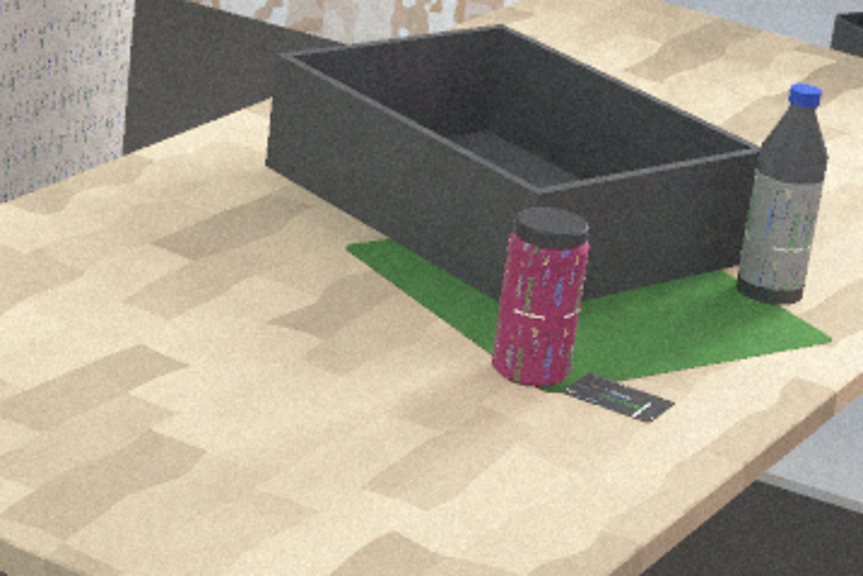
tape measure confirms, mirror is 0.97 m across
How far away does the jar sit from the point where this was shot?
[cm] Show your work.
Actual span: about 6.8 cm
Edge pixels: (501, 291), (580, 302)
Span in the image = sqrt((580 - 501)^2 + (302 - 291)^2) = 80 px
Focal length: about 2680 px
Depth = focal length * actual span / span in the image = 2680 * 6.8 / 80 = 227.8 cm
